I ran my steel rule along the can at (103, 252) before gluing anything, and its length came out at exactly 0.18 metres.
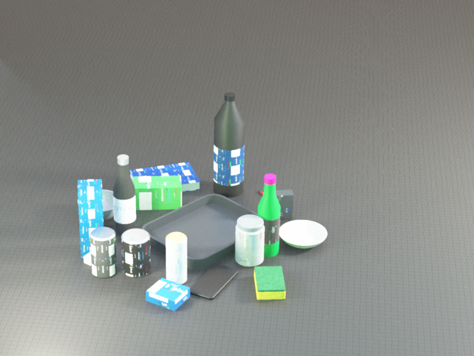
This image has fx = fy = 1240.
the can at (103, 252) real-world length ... 0.18 metres.
